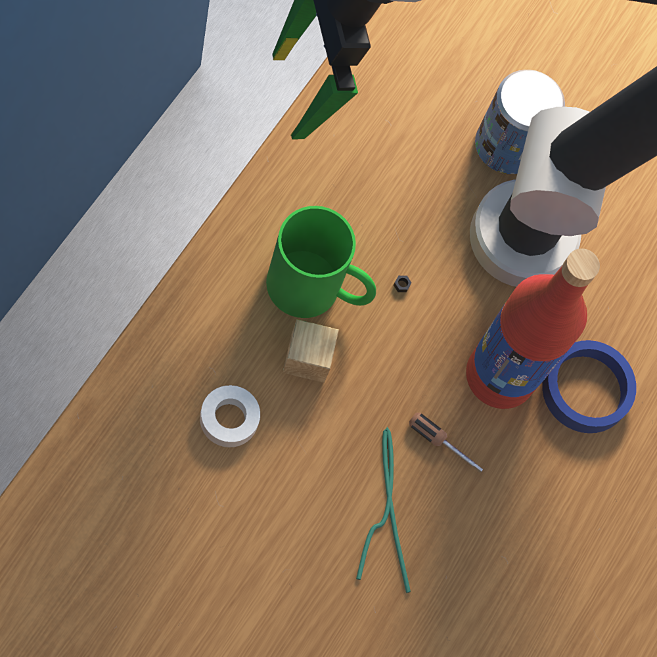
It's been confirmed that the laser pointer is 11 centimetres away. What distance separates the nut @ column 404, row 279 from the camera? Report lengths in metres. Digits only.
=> 1.72
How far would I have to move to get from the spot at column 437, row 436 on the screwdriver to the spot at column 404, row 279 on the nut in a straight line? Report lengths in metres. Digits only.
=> 0.18
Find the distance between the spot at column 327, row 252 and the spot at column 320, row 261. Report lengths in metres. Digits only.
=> 0.02
